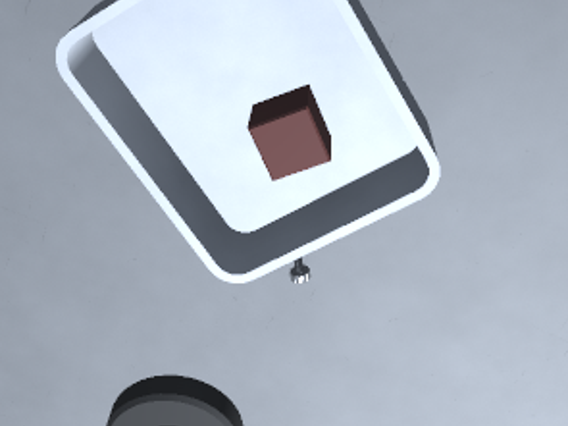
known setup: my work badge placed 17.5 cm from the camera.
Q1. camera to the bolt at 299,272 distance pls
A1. about 45.2 cm

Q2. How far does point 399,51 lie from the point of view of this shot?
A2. about 39.2 cm

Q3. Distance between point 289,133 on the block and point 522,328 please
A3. about 20.2 cm

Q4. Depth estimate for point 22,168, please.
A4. about 43.7 cm

